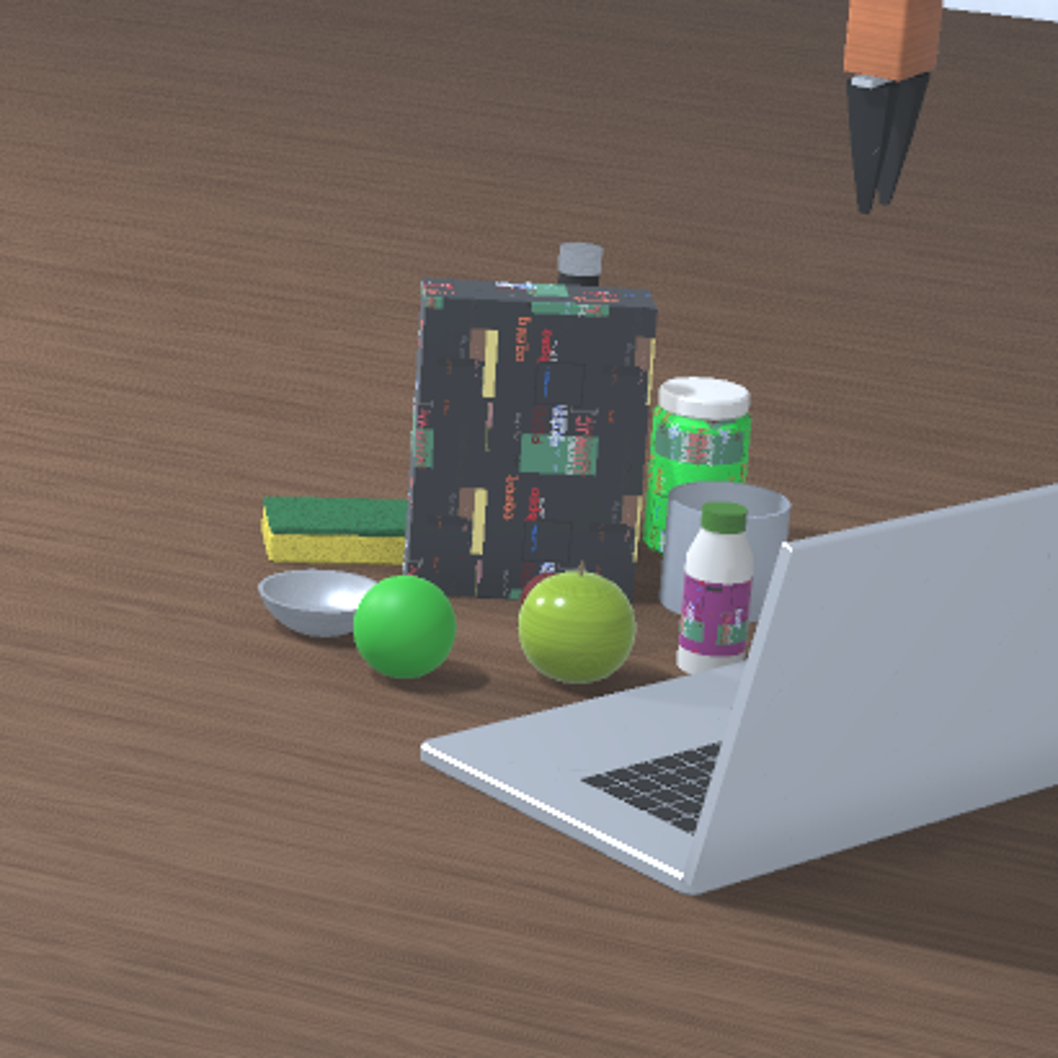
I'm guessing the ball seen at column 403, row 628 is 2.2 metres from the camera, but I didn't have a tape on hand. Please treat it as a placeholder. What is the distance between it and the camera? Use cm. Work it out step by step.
Real size ≈ 6.4 cm
Endpoints: (354, 627), (455, 627)
Apparent size = 455 − 354 = 101 px
Focal length ≈ 3400 px
Depth = focal length × real size / apparent size = 3400 × 6.4 / 101 = 215.4 cm
